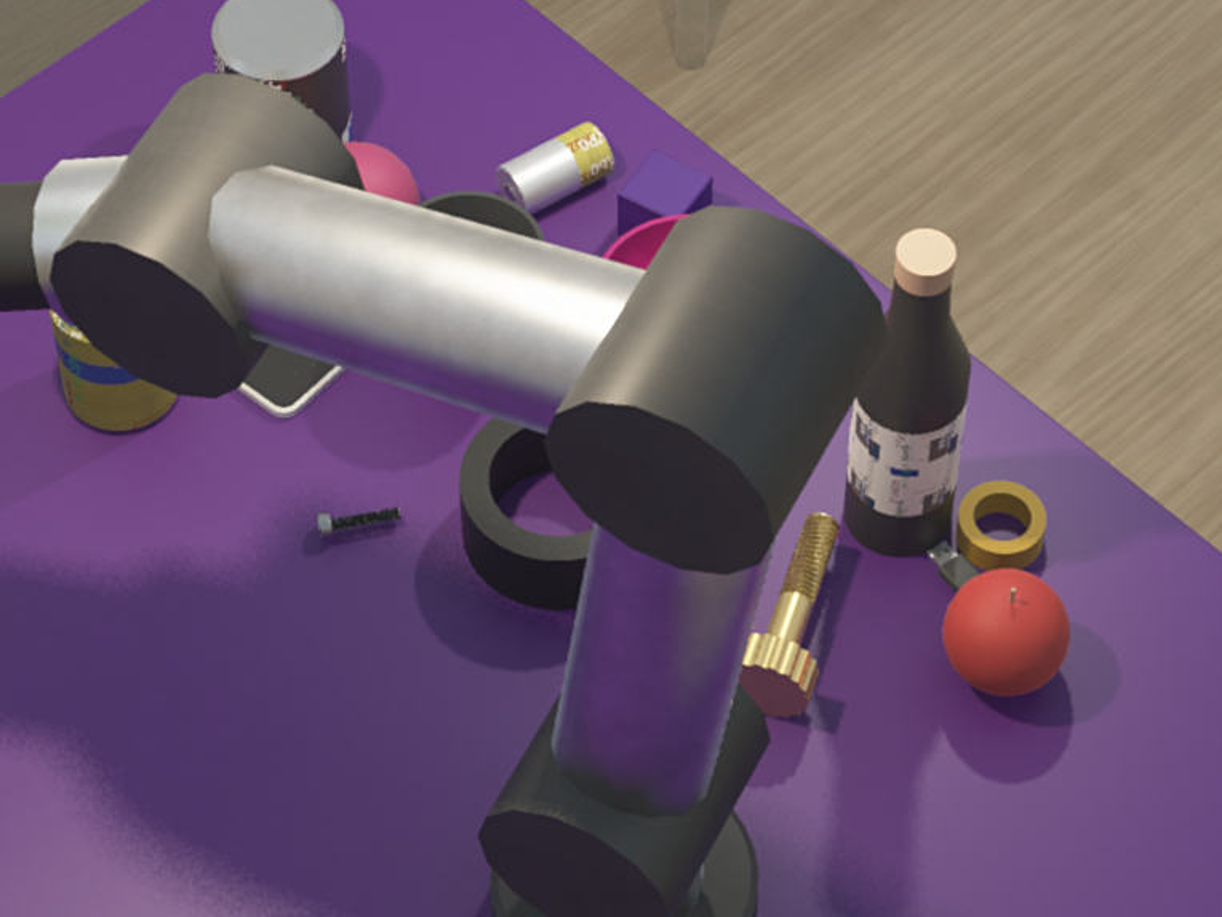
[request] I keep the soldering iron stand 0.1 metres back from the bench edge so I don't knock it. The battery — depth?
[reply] approx. 2.21 metres
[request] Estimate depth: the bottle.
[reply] approx. 1.99 metres
